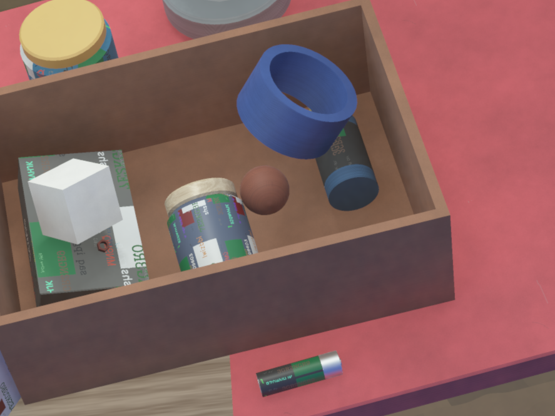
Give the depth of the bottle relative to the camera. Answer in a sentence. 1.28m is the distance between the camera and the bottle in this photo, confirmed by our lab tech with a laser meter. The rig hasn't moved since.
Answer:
Along the camera's viewing axis, the bottle is 1.28m out.
